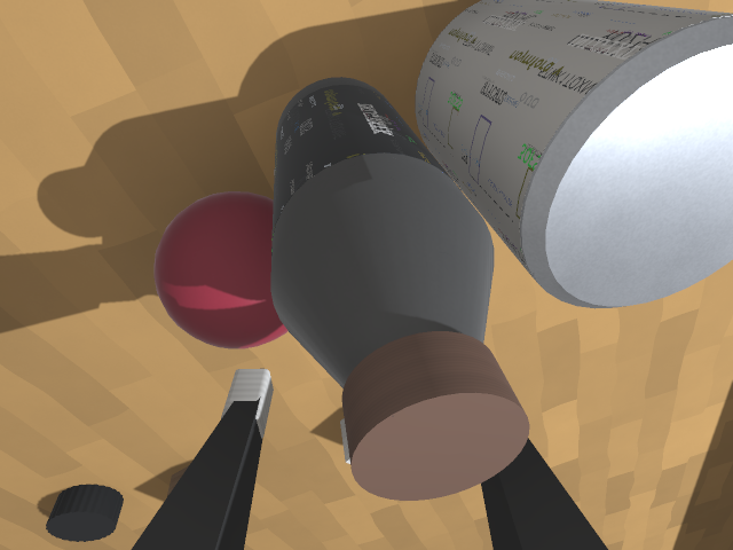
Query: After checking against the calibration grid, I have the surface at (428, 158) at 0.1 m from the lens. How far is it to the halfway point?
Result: That would be 0.05 m.
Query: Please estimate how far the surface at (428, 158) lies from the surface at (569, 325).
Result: I get 0.205 m.
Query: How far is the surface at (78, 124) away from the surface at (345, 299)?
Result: I get 0.142 m.
